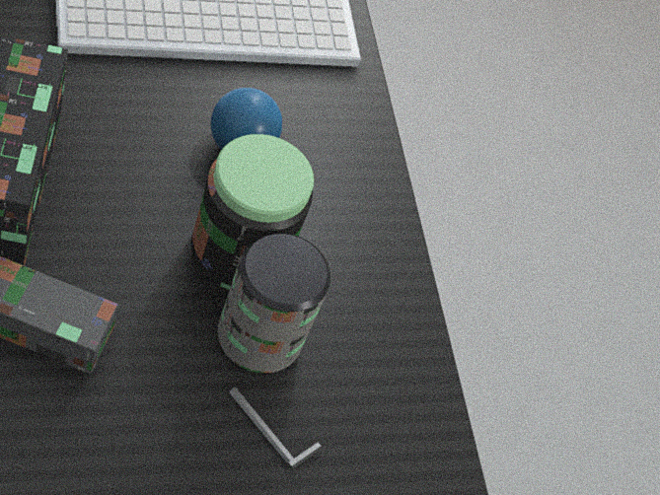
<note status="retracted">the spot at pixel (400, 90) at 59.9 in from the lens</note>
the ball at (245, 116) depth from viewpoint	45.6 in
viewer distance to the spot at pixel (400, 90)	94.6 in
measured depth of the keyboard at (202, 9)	50.5 in
